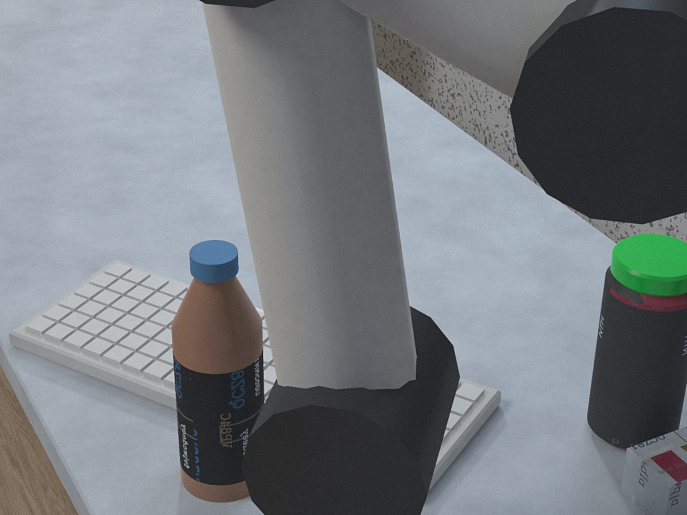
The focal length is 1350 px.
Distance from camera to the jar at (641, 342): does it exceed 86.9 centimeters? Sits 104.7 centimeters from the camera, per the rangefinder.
Yes
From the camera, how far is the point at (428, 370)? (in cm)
85
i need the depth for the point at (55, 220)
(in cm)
142.6
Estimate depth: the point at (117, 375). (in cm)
116.8
